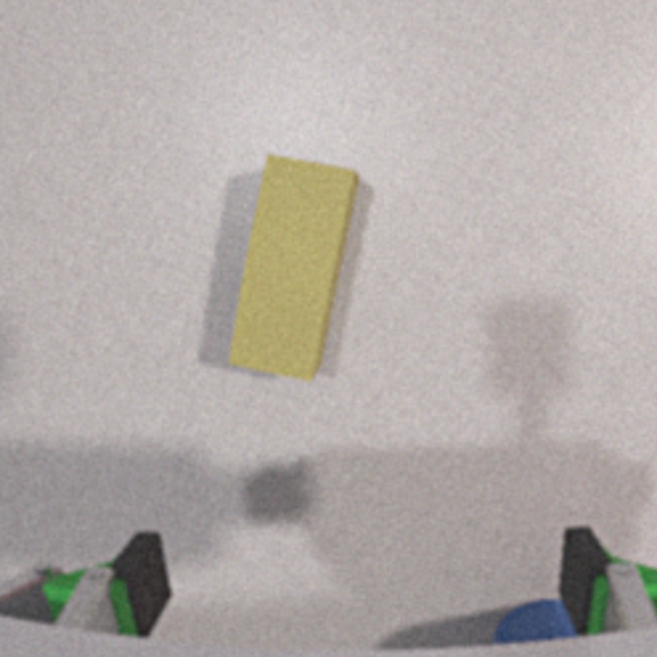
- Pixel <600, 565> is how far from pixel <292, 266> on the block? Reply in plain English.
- Taking depth into account, pixel <292, 266> on the block and pixel <600, 565> are 15.3 cm apart.
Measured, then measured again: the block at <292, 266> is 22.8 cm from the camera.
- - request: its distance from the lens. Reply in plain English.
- The distance between the lens and the block at <292, 266> is 22.8 cm.
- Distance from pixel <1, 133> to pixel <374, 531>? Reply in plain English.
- Measured point to point, pixel <374, 531> and pixel <1, 133> are 27.1 cm apart.
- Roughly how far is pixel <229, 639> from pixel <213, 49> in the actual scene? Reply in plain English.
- The segment joining pixel <229, 639> and pixel <213, 49> has a length of 29.8 cm.
